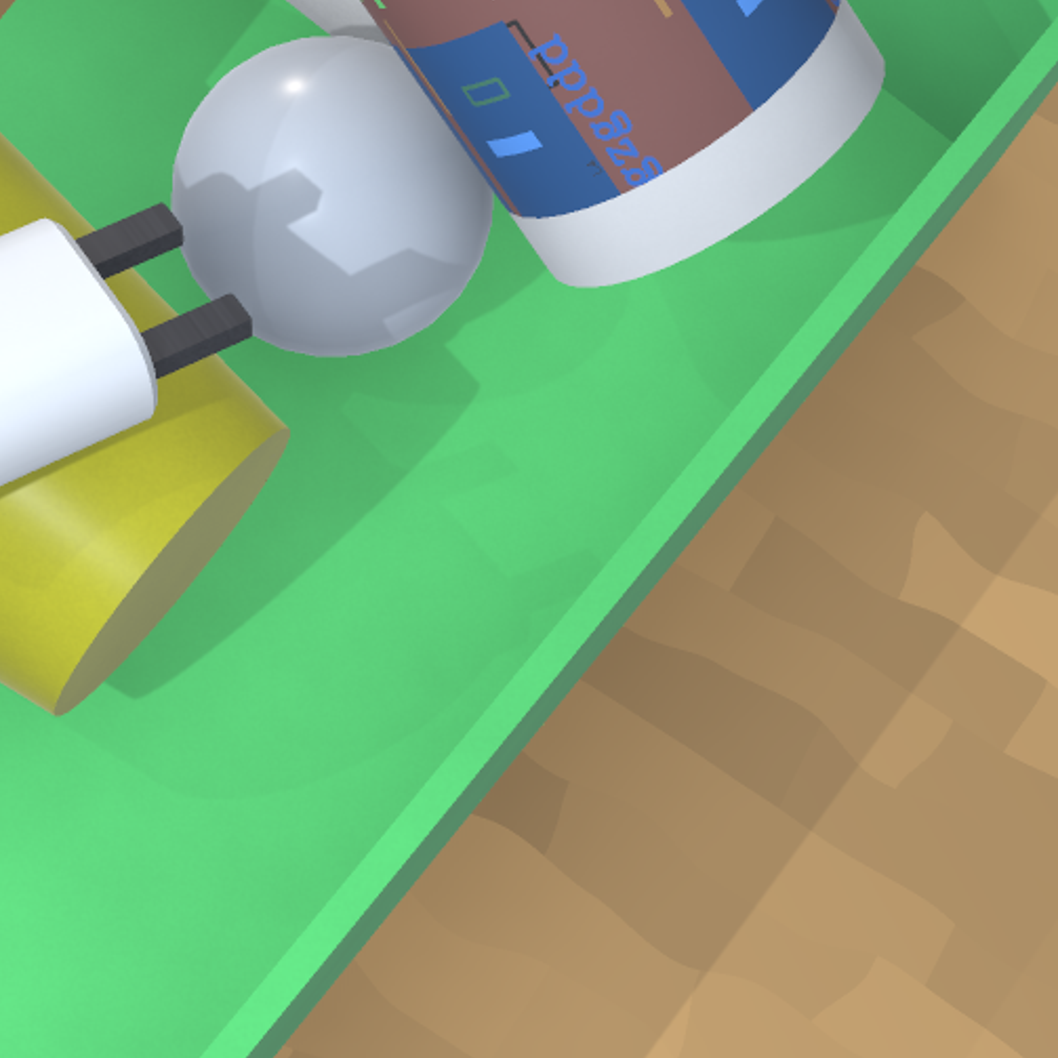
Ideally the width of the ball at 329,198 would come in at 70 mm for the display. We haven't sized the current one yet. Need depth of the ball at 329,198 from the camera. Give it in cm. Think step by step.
Physical size: about 5.1 cm
Edge pixels: (201, 288), (440, 120)
Size in pixels = sqrt((440 - 201)^2 + (288 - 120)^2) = 292 px
Focal length: about 3810 px
Depth = focal length * physical size / size in pixels = 3810 * 5.1 / 292 = 66.5 cm
